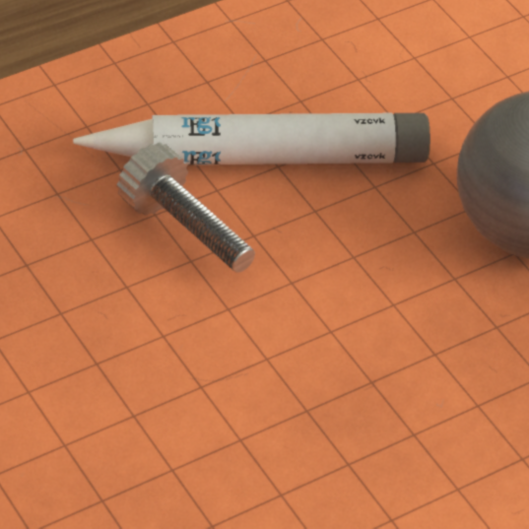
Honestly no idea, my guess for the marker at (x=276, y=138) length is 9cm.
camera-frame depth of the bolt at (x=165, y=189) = 82cm.
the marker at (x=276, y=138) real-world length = 12cm.
